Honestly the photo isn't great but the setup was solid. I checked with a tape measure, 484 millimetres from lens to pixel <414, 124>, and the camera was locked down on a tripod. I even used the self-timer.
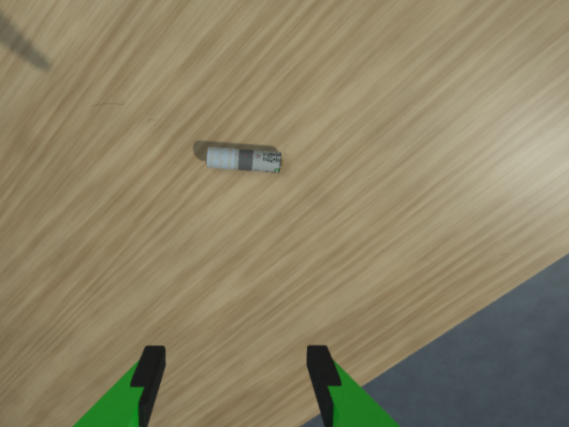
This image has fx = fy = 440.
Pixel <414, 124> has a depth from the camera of 484 millimetres.
